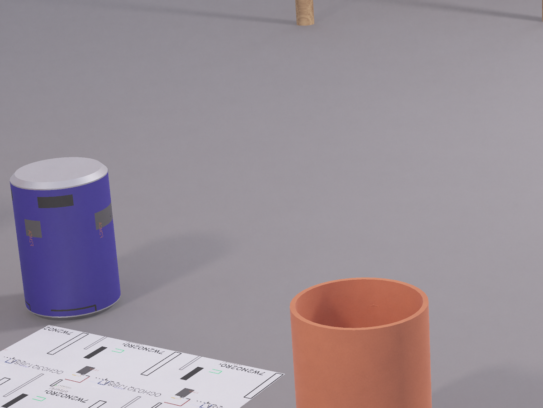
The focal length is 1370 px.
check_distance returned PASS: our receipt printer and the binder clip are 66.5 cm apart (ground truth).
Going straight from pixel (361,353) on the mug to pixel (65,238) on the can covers 35.2 cm.
